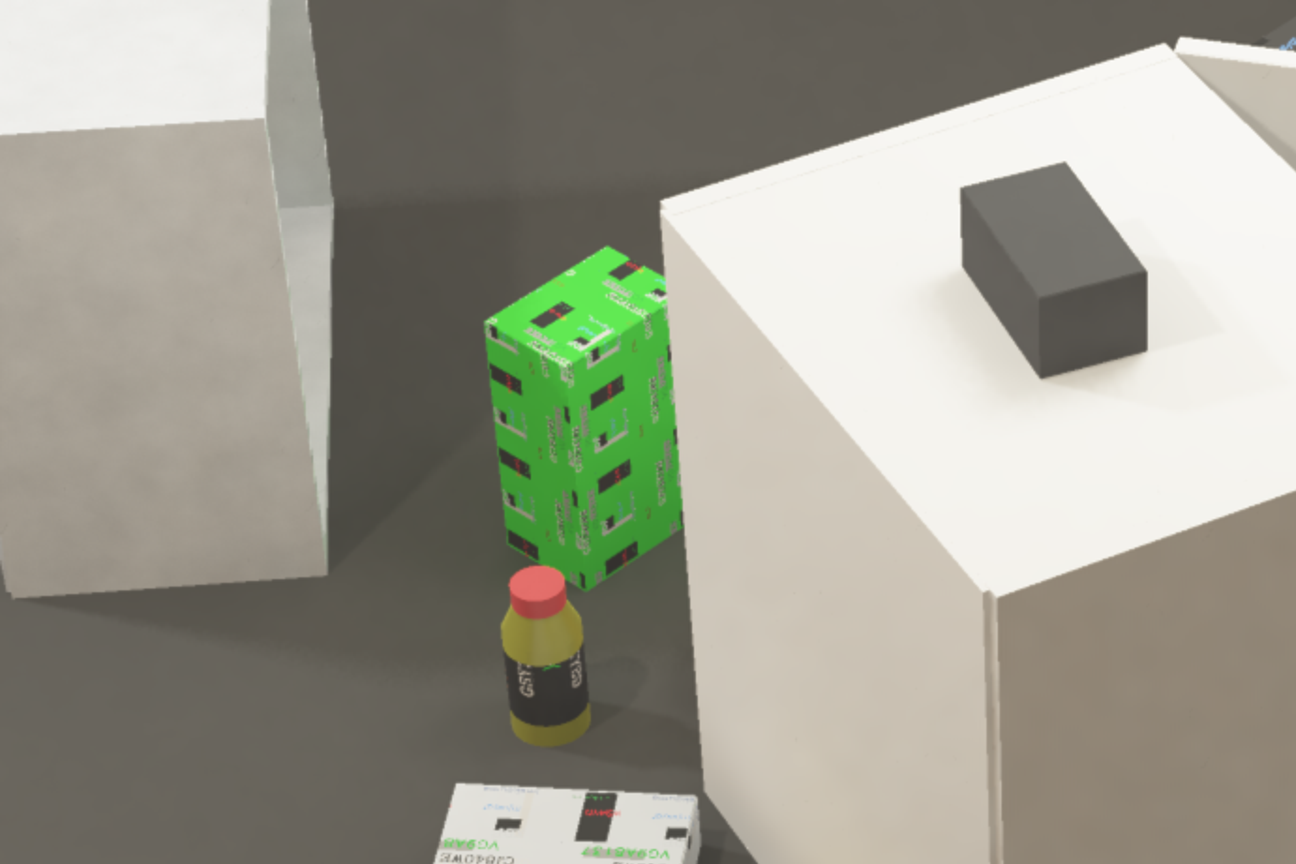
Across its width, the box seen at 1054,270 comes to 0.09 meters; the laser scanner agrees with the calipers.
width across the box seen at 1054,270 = 0.09 meters.
